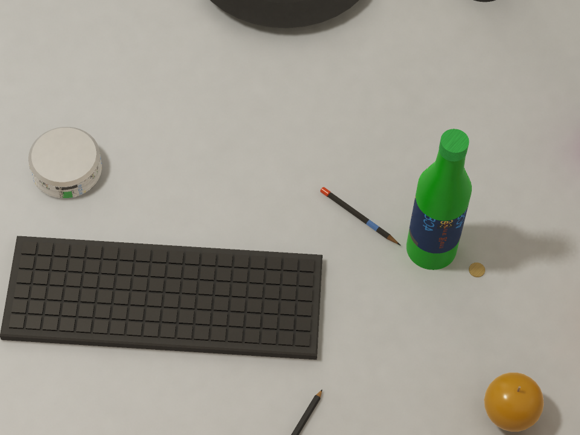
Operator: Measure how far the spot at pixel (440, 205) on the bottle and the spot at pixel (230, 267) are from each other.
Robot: The vector from the spot at pixel (440, 205) on the bottle to the spot at pixel (230, 267) has a length of 0.9 feet.
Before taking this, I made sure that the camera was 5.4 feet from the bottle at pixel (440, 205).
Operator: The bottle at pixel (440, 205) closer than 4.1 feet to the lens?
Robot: No
